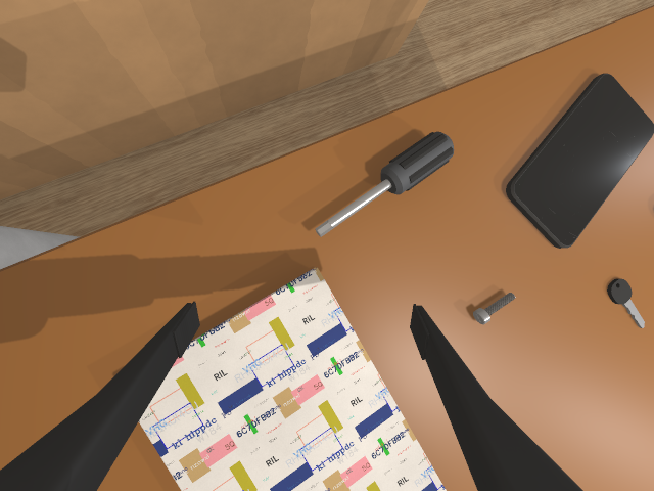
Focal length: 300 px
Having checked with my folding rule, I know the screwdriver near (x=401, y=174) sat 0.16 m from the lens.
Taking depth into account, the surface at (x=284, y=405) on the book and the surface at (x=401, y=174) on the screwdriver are 0.132 m apart.
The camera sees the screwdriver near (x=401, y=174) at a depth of 0.16 m.
